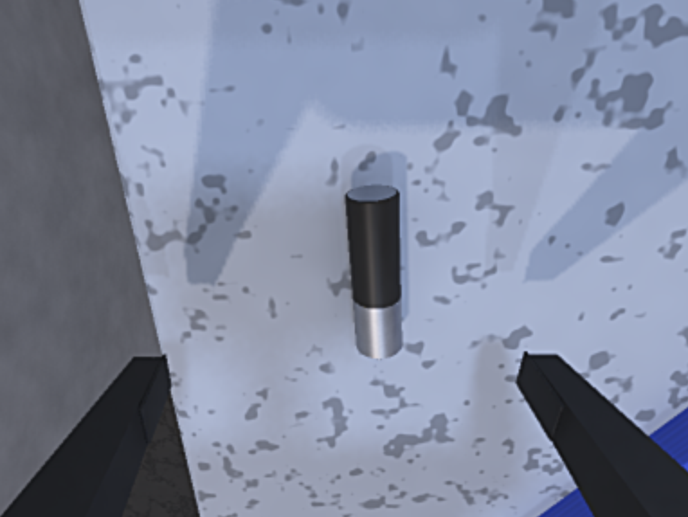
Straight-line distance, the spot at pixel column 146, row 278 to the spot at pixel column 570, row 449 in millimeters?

120

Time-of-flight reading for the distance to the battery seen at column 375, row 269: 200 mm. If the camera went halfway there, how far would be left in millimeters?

100

